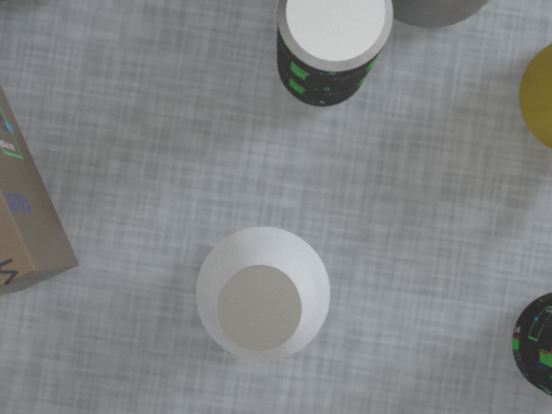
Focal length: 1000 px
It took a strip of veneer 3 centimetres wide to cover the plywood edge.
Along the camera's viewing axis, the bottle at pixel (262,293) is 35.4 centimetres out.
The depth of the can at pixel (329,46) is 45.4 centimetres.
